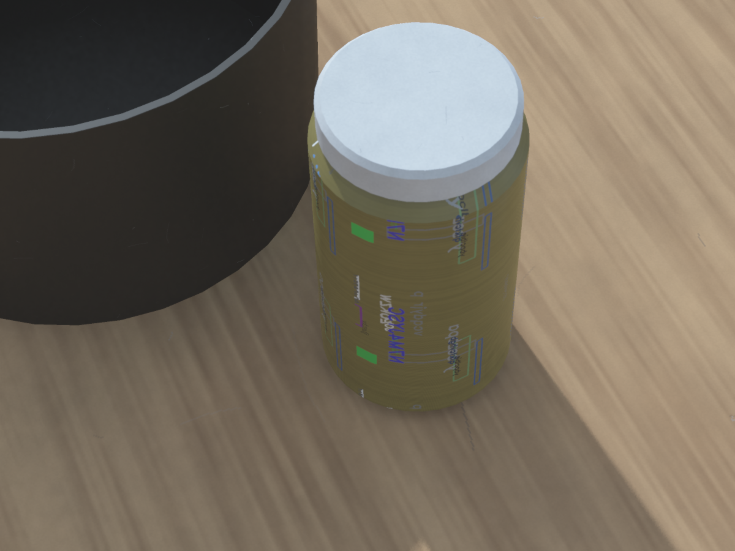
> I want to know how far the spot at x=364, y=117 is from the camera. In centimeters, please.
approx. 50.7 centimeters
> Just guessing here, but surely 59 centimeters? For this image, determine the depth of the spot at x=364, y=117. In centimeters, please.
approx. 50.7 centimeters
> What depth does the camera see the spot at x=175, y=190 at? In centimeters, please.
approx. 58.3 centimeters
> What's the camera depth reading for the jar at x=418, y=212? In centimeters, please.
approx. 50.7 centimeters
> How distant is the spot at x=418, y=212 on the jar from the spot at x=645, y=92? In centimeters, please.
approx. 22.5 centimeters
